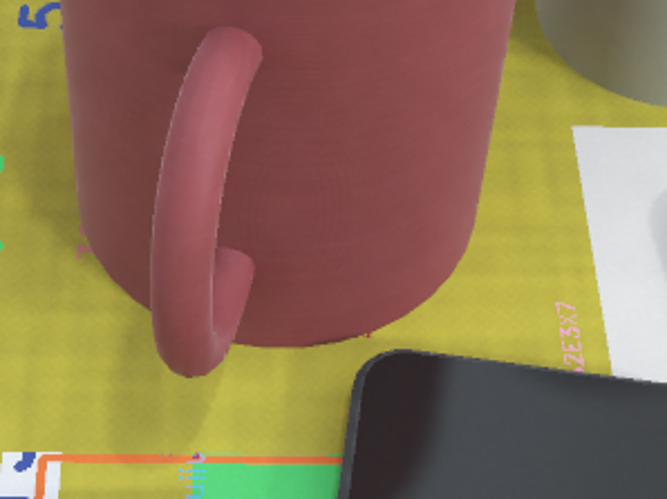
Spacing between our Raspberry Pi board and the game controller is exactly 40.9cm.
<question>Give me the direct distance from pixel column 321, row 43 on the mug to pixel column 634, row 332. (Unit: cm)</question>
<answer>10.6cm.</answer>
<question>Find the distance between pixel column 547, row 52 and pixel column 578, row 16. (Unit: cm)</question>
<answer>1.9cm.</answer>
